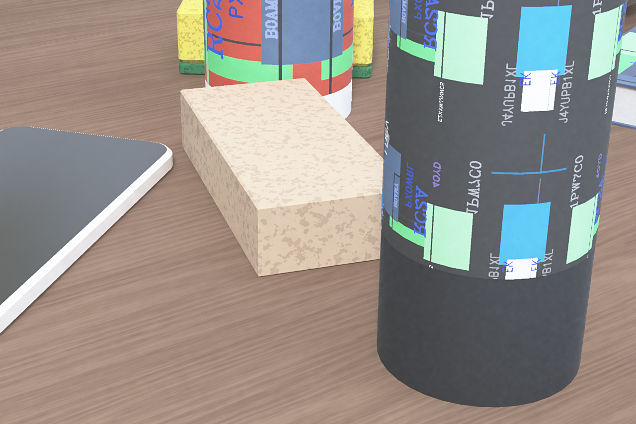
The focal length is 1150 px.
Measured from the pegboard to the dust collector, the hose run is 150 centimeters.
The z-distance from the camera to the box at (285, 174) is 39.2 centimeters.
